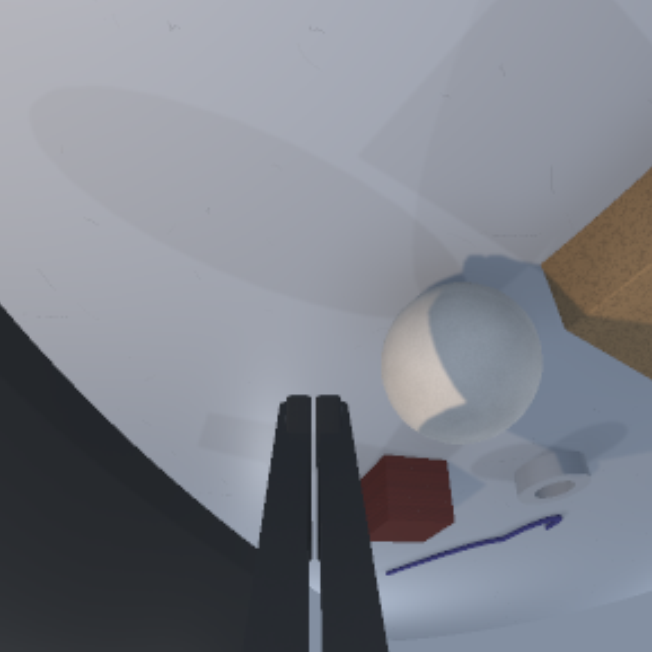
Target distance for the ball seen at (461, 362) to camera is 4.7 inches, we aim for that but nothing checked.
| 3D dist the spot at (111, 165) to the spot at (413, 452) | 10.3 inches |
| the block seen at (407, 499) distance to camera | 13.5 inches |
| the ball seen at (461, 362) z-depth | 7.5 inches |
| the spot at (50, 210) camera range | 7.9 inches |
